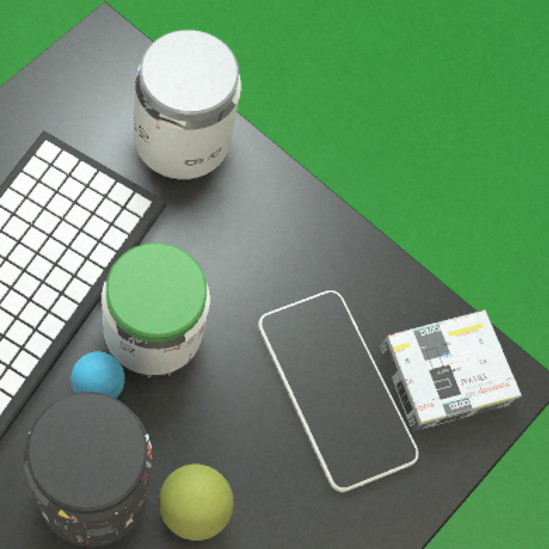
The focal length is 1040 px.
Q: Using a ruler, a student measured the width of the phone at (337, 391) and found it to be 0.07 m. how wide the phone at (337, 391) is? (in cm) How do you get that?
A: Actual size = 7.0 cm (as stated)
Answer: 7.0 cm
